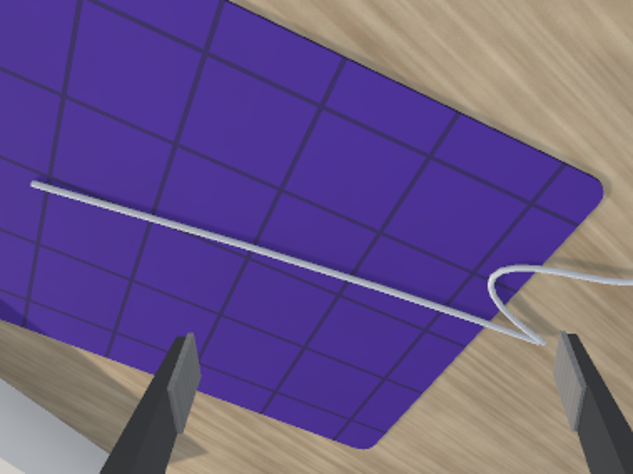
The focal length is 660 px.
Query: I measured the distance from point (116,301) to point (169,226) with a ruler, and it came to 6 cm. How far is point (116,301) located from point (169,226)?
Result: 6 cm
